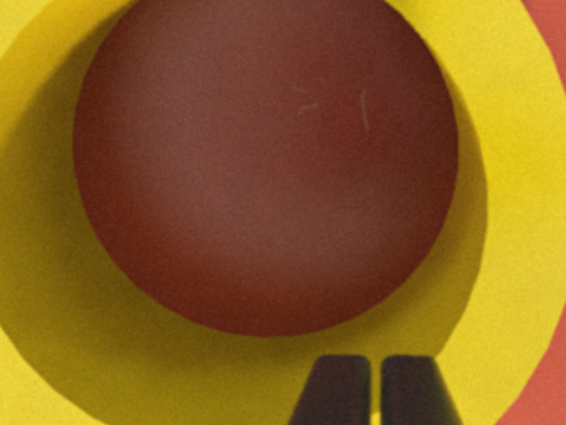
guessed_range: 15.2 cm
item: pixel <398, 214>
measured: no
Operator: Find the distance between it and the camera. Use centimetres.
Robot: about 17.9 cm
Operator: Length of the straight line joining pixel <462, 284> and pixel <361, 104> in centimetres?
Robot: about 4.9 cm
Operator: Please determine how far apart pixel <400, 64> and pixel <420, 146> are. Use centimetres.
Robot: about 1.7 cm
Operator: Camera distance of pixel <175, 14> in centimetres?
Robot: about 17.5 cm
